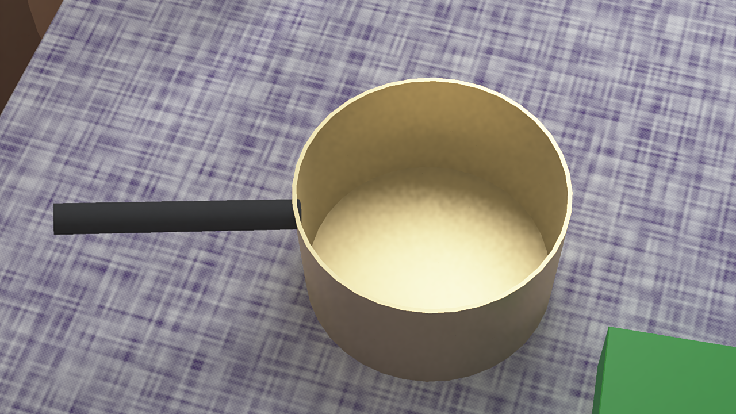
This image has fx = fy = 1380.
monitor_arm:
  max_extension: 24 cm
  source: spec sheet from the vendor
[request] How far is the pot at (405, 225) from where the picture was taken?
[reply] 109.7 cm.
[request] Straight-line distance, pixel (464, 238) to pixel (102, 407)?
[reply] 30.9 cm.
